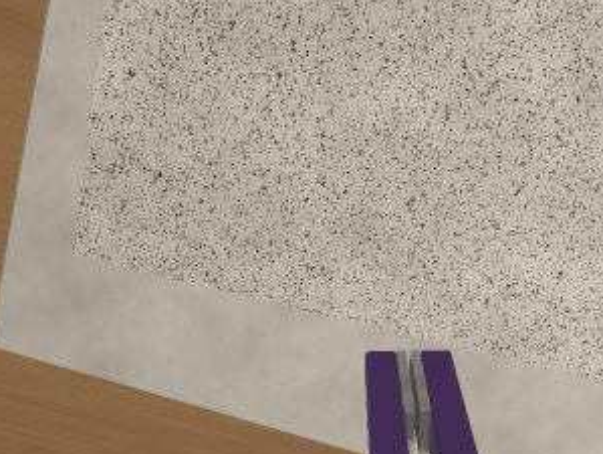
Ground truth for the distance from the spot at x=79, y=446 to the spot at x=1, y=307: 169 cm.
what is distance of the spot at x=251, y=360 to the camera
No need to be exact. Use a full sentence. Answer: The depth of the spot at x=251, y=360 is 59 cm.
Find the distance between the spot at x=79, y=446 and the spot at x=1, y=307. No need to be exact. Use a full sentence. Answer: A straight line from the spot at x=79, y=446 to the spot at x=1, y=307 would be 169 cm long.
